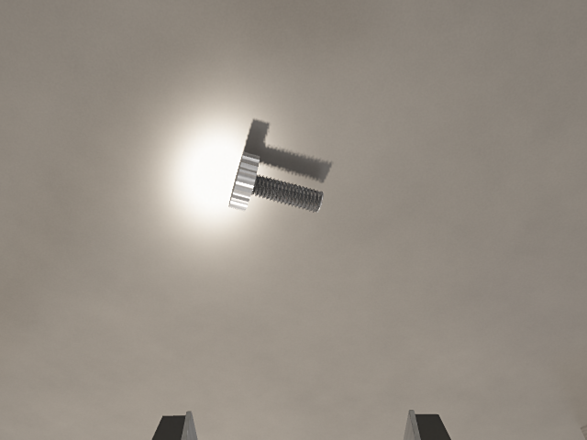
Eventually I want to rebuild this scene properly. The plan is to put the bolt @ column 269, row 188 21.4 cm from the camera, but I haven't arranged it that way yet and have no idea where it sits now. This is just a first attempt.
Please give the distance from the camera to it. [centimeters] about 20.5 cm
